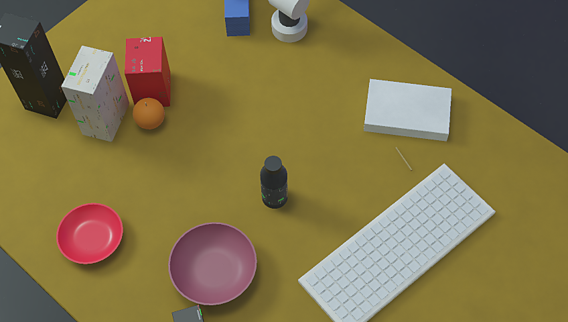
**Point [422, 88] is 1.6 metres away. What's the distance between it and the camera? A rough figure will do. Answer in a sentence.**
Point [422, 88] has a depth from the camera of 1.6 metres.

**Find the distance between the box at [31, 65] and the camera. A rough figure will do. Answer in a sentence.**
The camera sees the box at [31, 65] at a depth of 1.5 metres.

